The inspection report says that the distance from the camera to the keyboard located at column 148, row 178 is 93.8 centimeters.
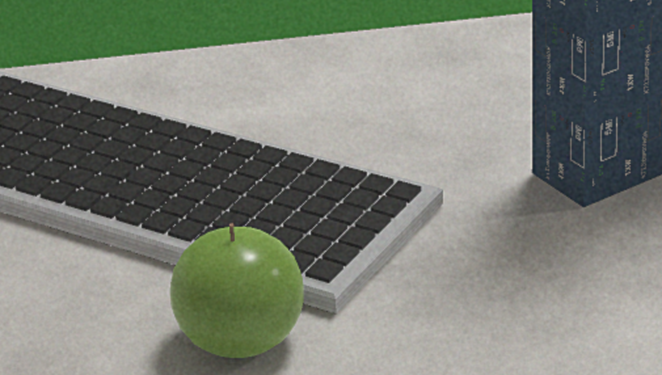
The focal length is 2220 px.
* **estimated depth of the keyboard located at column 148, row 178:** 93.8 centimeters.
